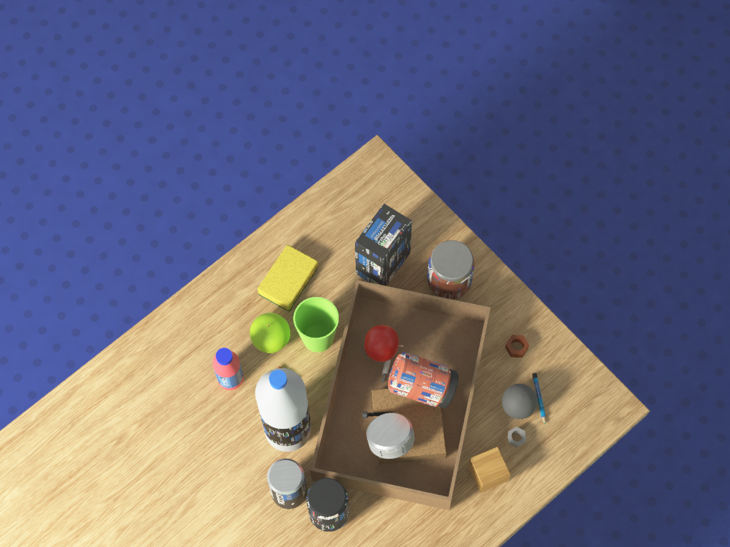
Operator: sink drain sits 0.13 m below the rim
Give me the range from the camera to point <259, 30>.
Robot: About 4 m.
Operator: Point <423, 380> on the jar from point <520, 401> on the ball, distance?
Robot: Around 0.2 m.
